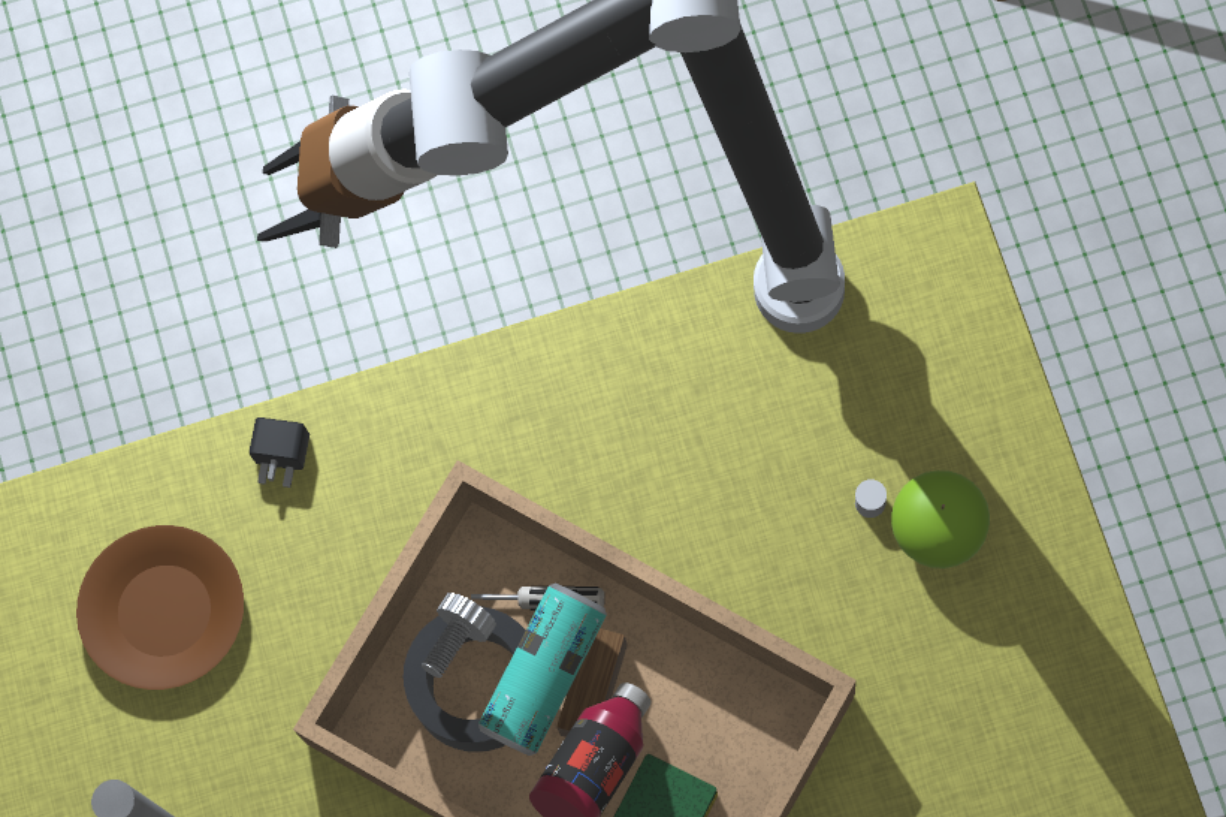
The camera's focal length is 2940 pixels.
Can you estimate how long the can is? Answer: Around 0.13 metres long.
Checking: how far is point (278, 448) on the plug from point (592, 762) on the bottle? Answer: I'd say 0.4 metres.
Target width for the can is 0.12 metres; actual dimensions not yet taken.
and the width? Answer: 0.05 metres or so.
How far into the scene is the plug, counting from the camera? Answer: Looks like 2.5 metres.
